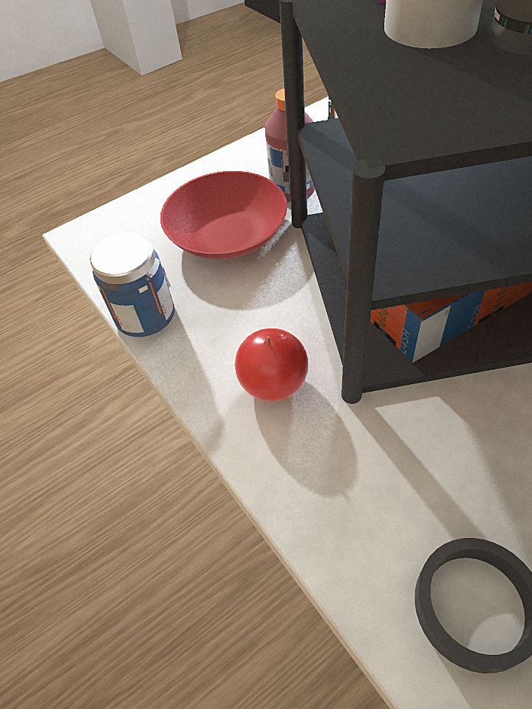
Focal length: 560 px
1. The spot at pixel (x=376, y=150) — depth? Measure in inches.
about 14.5 inches
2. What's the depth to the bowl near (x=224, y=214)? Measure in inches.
about 29.8 inches
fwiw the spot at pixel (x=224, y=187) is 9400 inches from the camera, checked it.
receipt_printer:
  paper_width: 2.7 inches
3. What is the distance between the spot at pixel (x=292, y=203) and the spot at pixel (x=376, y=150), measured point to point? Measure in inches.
about 13.6 inches
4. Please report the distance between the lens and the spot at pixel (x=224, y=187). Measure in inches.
That 9400 inches doesn't fit this picture. I'd estimate 29.9 inches.
